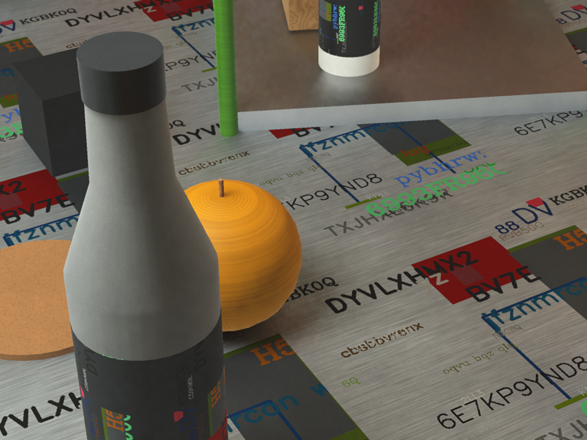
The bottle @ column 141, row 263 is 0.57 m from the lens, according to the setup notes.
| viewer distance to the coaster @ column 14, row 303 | 0.85 m |
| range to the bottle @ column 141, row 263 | 0.57 m |
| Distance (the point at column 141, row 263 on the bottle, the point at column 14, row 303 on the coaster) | 0.308 m |
